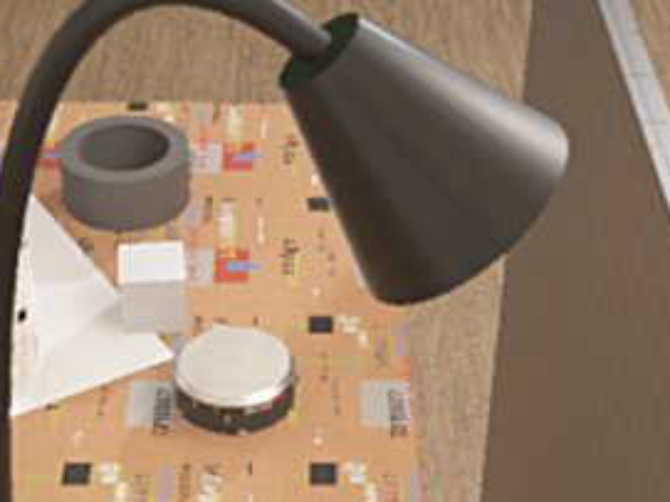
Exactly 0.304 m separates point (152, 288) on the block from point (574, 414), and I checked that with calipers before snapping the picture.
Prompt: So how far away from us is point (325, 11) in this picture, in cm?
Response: 340.2

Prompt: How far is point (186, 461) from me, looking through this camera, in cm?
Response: 96.1

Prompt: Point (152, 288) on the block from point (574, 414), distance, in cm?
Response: 30.4

